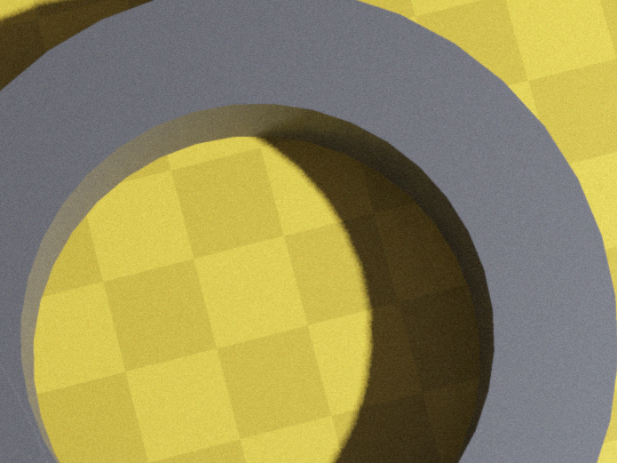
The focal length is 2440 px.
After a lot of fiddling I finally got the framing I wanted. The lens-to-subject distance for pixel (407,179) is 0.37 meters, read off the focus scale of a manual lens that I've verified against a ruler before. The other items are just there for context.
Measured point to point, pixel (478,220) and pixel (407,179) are 0.02 meters apart.
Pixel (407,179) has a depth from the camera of 0.37 meters.
